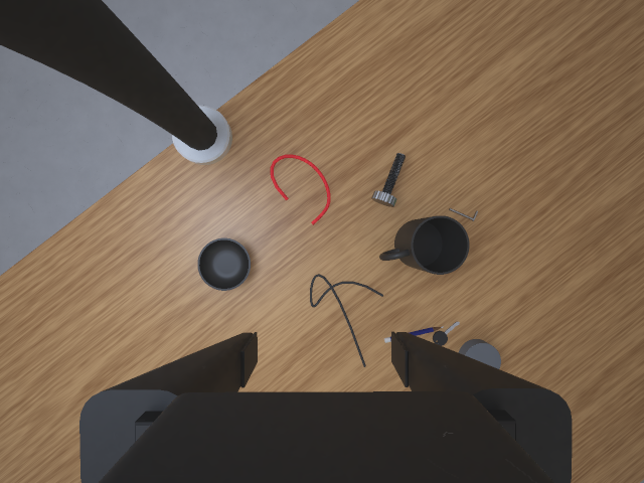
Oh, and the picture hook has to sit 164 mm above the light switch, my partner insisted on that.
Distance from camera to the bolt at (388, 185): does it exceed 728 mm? No
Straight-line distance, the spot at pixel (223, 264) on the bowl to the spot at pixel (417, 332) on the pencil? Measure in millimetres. 333 mm
